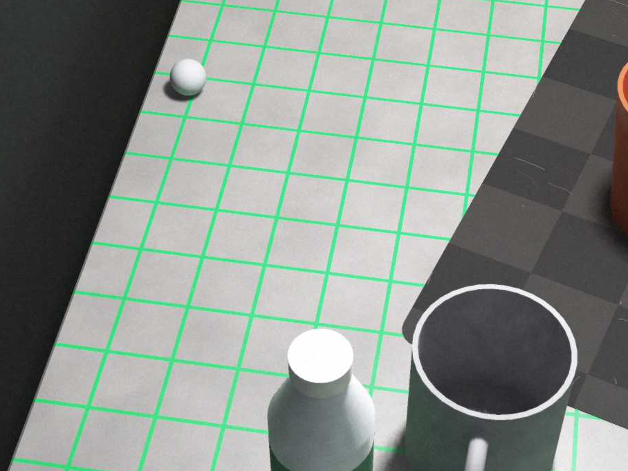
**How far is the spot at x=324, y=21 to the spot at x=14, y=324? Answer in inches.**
approx 12.7 inches

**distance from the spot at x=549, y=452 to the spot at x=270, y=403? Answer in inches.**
About 6.7 inches.

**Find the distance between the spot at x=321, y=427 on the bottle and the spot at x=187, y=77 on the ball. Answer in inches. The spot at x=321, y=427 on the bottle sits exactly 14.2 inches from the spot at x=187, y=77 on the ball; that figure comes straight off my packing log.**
Using the given value, 14.2 inches.

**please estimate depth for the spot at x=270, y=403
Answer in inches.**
It's 24.2 inches away.

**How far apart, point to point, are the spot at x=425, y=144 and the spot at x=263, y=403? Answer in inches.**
I get 8.7 inches.

